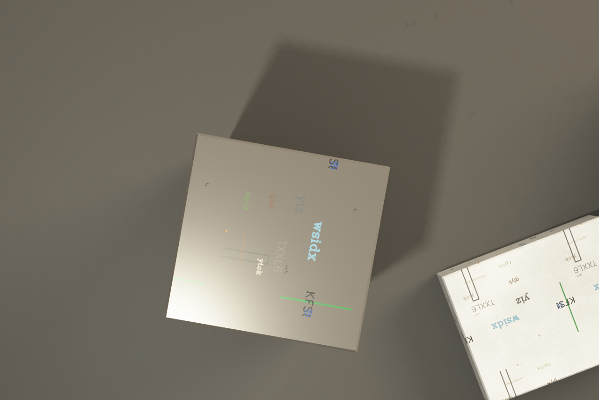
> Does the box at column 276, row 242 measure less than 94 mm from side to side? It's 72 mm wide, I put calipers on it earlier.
yes
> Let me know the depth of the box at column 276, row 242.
approx. 508 mm
